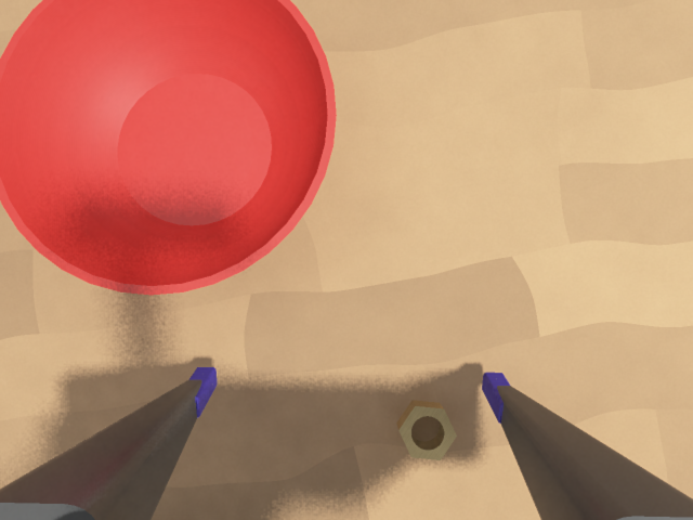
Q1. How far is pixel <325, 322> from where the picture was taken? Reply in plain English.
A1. The camera sees pixel <325, 322> at a depth of 7.2 in.

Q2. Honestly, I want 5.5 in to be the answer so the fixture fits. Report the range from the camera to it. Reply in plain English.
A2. Along the camera's viewing axis, pixel <325, 322> is 7.2 in out.

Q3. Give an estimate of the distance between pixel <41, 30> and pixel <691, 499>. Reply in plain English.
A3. As the crow flies, pixel <41, 30> to pixel <691, 499> is 9.4 in.

